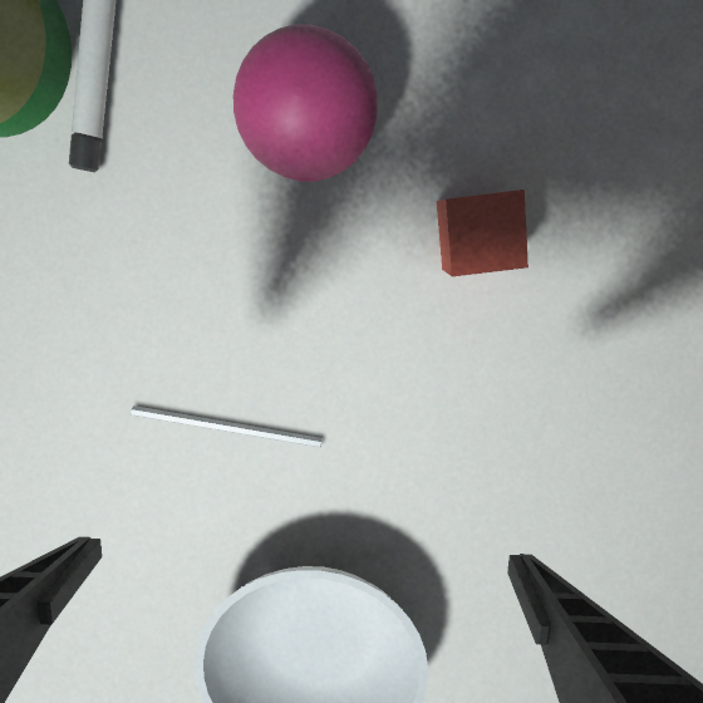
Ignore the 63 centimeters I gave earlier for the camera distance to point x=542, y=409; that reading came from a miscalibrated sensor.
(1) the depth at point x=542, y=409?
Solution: Approximately 19.9 centimeters.
